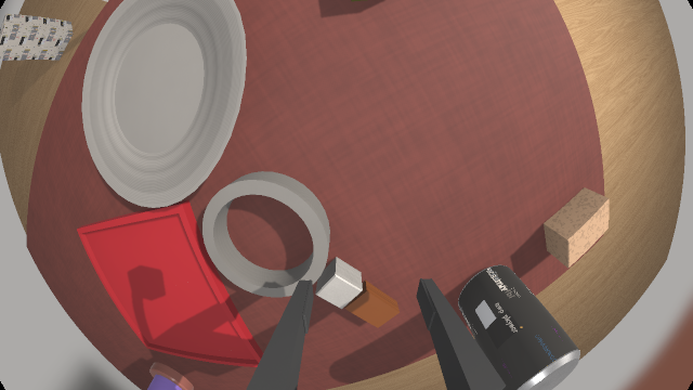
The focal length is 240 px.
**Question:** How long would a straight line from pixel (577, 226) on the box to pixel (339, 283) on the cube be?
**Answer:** From pixel (577, 226) on the box to pixel (339, 283) on the cube it is 218 millimeters.

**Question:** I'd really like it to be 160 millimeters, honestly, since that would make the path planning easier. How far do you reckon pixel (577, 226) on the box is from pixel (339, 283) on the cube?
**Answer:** The straight-line distance between pixel (577, 226) on the box and pixel (339, 283) on the cube is 218 millimeters.

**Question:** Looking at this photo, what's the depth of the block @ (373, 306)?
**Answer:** The block @ (373, 306) is at a depth of 190 millimeters.

